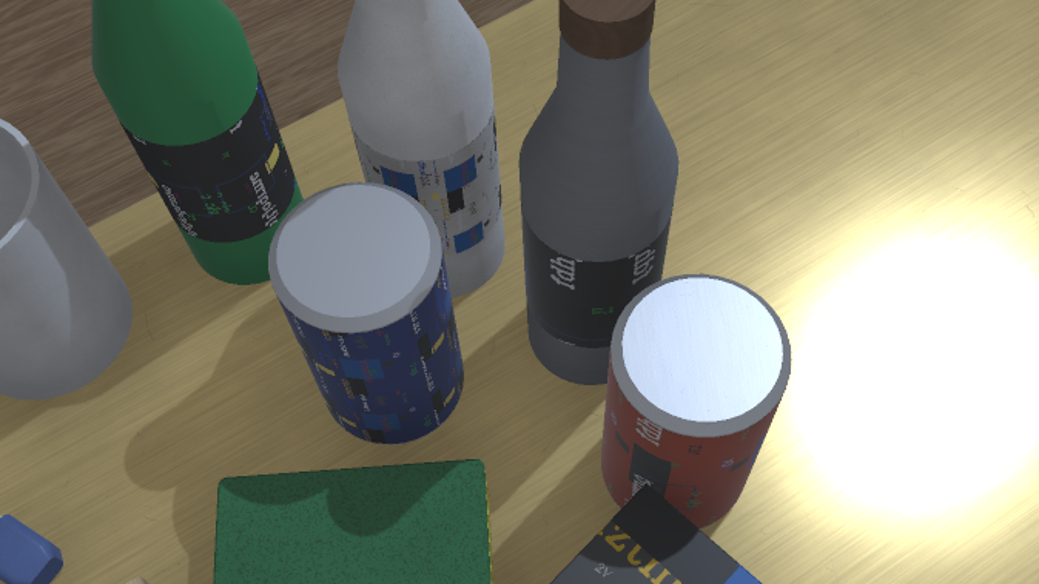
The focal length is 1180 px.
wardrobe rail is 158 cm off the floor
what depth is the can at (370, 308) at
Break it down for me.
Physical size ≈ 6.3 cm
Edges: (299, 346), (447, 279)
Size in pixels = sqrt((447 - 299)^2 + (346 - 279)^2) = 162 px
Distance = focal length * physical size / size in pixels = 1180 * 6.3 / 162 = 45.9 cm
